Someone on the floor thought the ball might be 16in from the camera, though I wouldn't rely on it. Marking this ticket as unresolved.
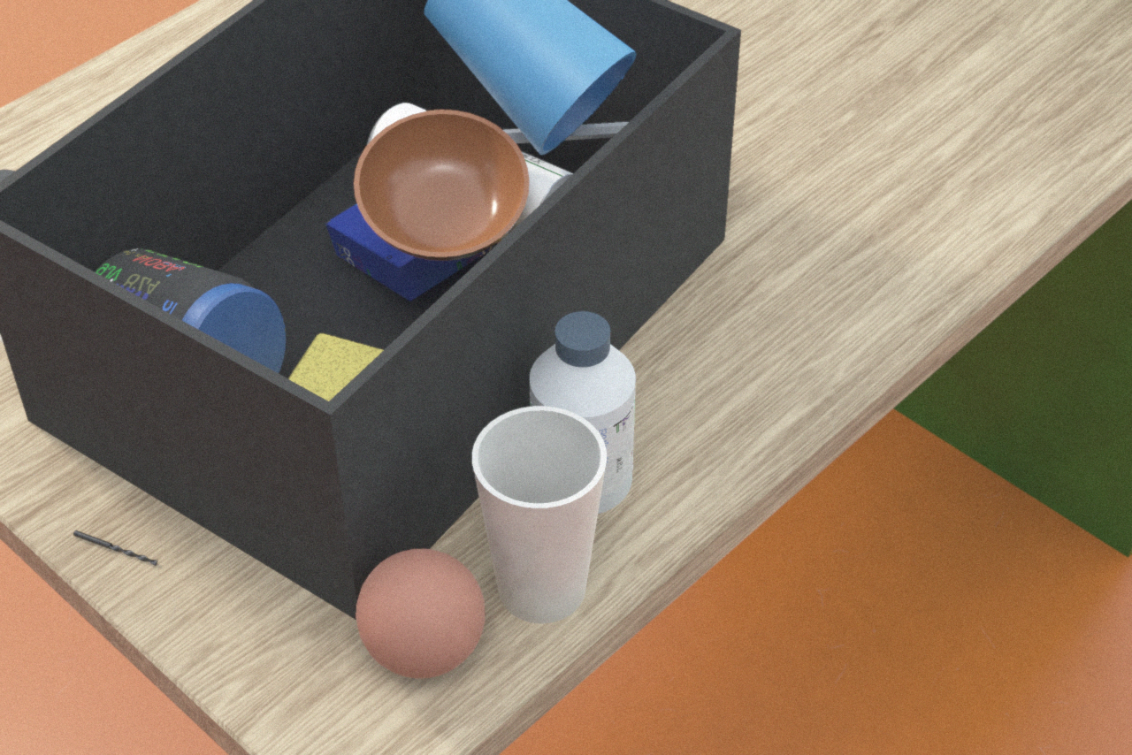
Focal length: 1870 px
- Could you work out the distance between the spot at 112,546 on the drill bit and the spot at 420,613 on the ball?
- About 8.4in
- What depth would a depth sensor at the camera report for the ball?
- About 37.7in
